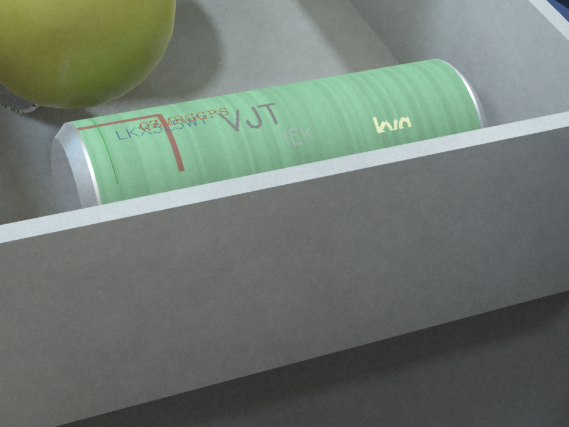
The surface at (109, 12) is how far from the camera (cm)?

33.4

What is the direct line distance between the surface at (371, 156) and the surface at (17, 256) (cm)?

9.6

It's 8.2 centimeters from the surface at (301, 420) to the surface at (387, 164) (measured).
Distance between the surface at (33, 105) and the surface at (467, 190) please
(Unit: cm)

17

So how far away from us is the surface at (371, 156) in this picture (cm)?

30

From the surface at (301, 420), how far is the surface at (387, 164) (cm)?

8.2

